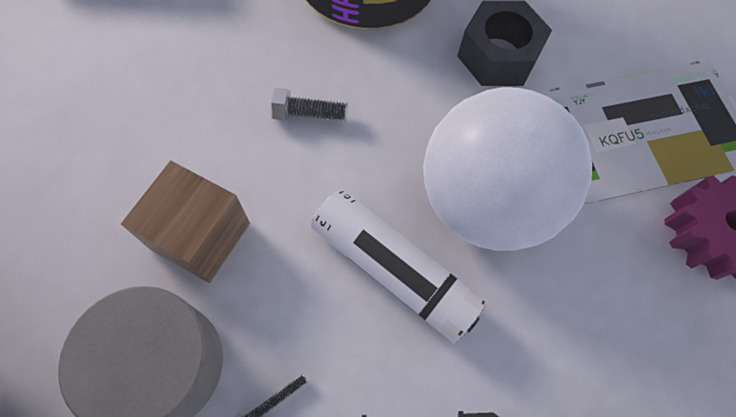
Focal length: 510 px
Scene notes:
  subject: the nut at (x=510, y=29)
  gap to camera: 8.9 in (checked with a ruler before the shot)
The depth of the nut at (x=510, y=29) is 8.9 in.
